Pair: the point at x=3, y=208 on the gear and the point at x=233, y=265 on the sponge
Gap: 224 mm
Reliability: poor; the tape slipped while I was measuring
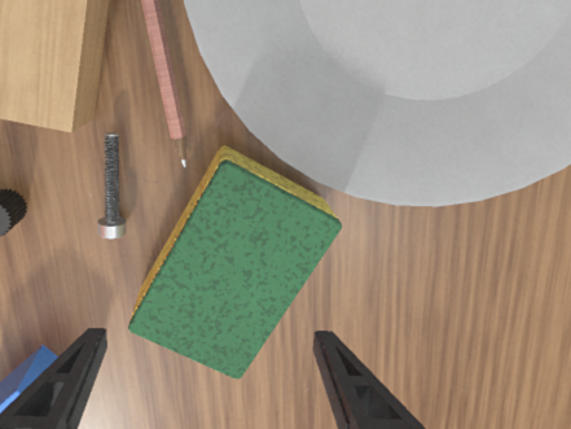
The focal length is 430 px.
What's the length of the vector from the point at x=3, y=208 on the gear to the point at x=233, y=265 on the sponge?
120 mm

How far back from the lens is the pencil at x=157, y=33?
196 mm

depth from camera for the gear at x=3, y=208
203 mm

